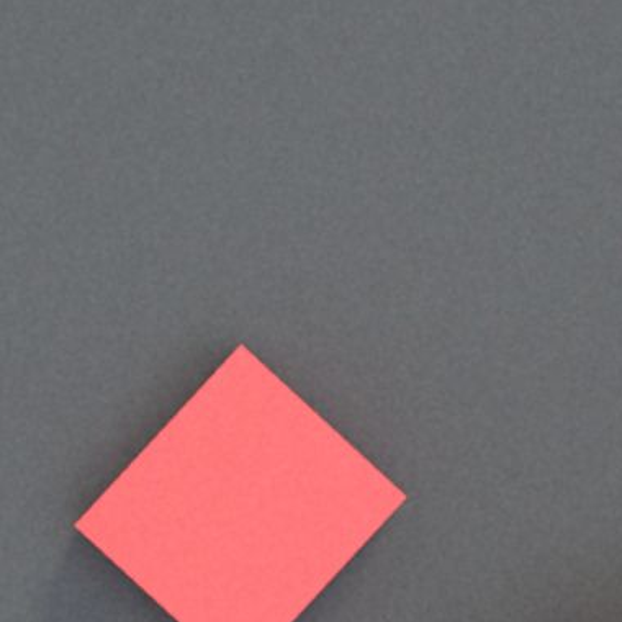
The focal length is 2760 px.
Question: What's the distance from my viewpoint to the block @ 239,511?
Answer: 367 millimetres

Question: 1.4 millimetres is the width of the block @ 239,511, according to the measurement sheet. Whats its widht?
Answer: It looks closer to 33 millimetres, so I'd double-check that 1.4 millimetres.

